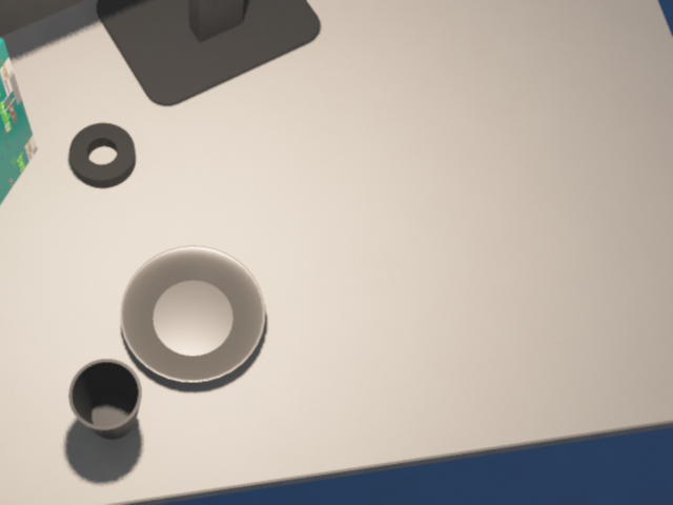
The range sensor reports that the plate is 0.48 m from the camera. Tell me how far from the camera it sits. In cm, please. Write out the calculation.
Distance ≈ 48.0 cm (given)
There's nothing to calculate: the depth is 48.0 cm.
